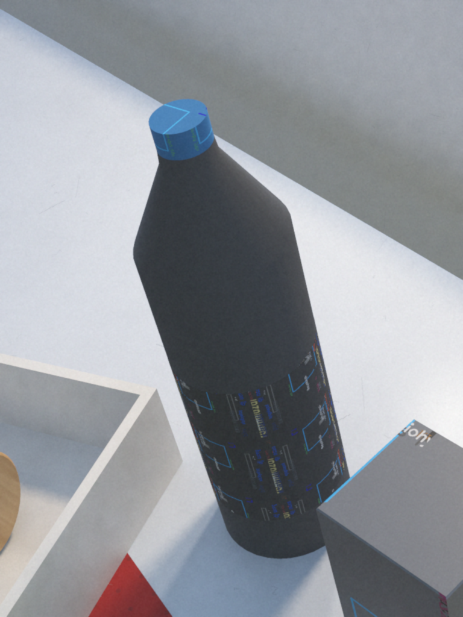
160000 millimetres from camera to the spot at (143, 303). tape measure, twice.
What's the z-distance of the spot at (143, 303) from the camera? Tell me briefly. Roughly 1001 millimetres. The 160000 millimetres figure must have the wrong number or unit.
